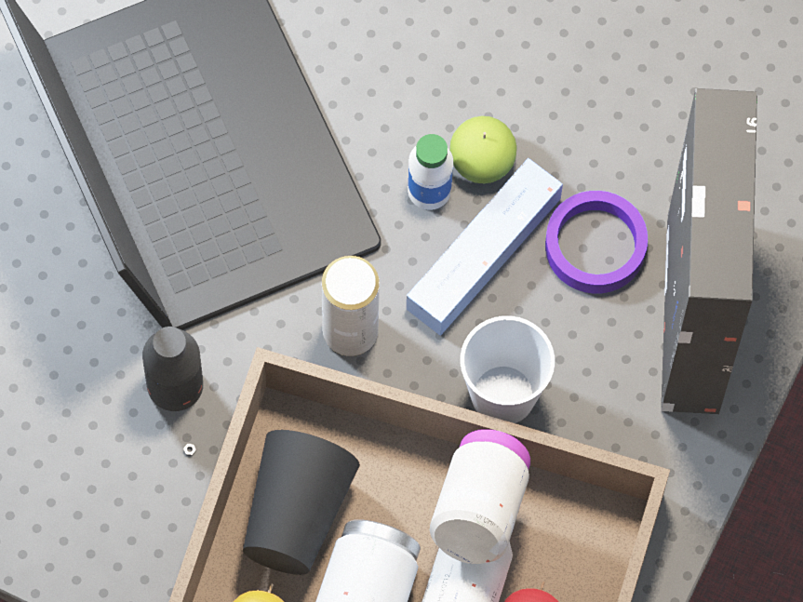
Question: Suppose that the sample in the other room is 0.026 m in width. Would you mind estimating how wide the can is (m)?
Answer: Roughly 0.05 m.

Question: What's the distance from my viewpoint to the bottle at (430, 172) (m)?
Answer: Roughly 3.47 m.

